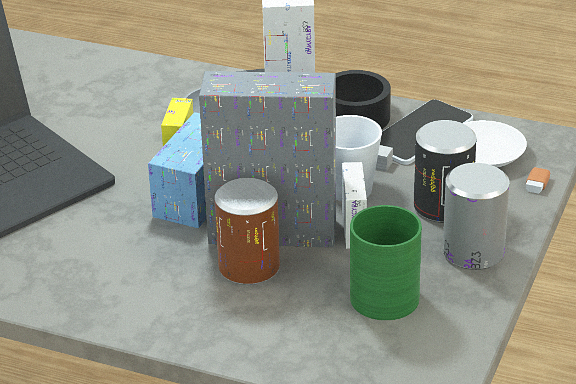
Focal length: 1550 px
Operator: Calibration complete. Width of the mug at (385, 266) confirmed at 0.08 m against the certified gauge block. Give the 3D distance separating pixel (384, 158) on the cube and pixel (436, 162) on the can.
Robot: approx. 0.15 m
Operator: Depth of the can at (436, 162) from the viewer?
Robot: approx. 1.9 m
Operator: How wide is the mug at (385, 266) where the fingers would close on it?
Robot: 0.08 m
